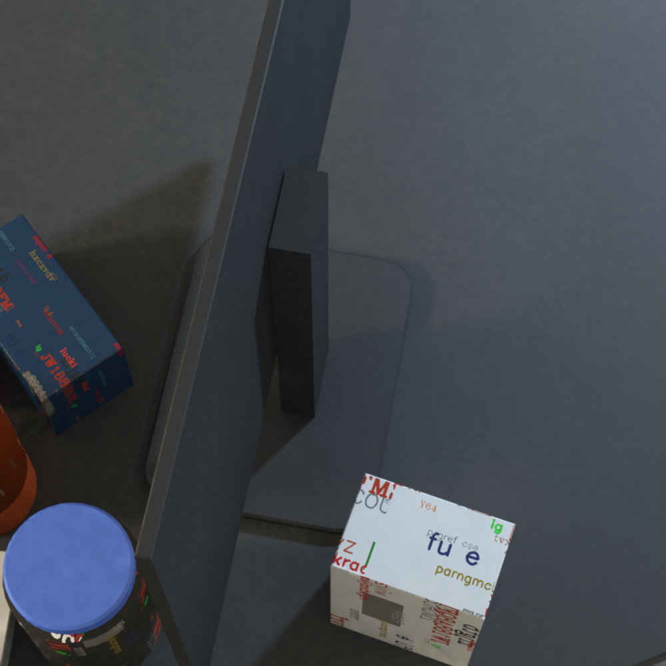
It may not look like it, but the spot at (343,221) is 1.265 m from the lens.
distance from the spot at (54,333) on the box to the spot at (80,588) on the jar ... 0.222 m
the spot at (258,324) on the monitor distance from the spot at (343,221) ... 0.311 m
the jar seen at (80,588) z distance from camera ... 0.997 m
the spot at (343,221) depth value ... 1.265 m
